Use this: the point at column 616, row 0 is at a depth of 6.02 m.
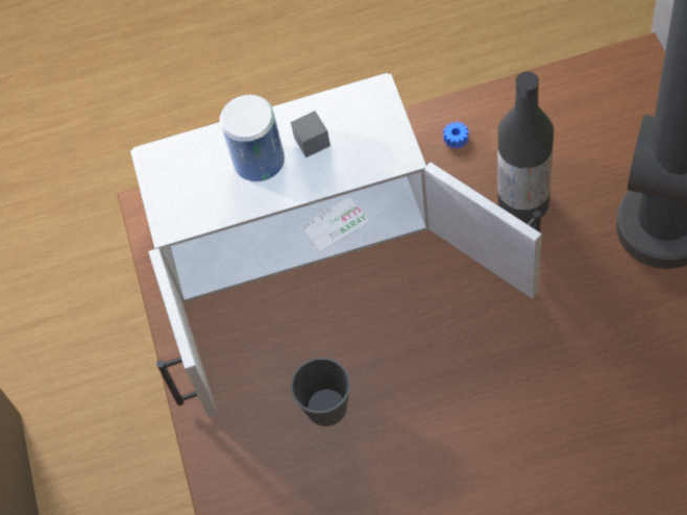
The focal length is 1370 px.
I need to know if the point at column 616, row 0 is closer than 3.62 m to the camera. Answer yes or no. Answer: no
